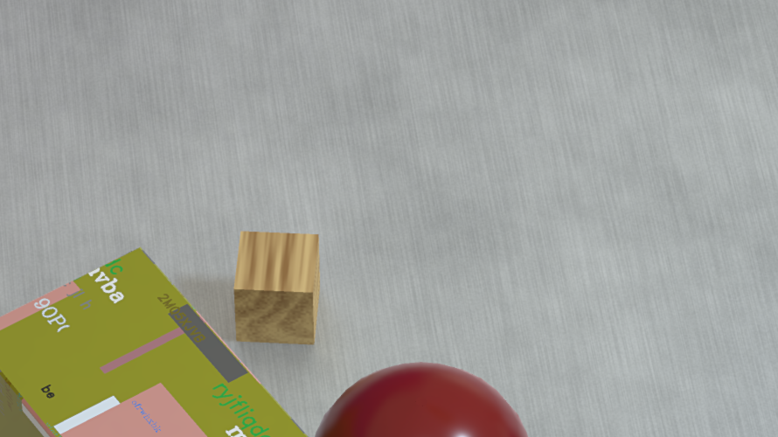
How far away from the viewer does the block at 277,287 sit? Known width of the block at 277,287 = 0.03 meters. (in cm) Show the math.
True size: about 3.0 cm (as stated)
Endpoints: (234, 285), (319, 289)
Size in pixels = sqrt((319 - 234)^2 + (289 - 285)^2) = 85 px
Focal length: about 4150 px
Depth = focal length * true size / size in pixels = 4150 * 3.0 / 85 = 146.5 cm
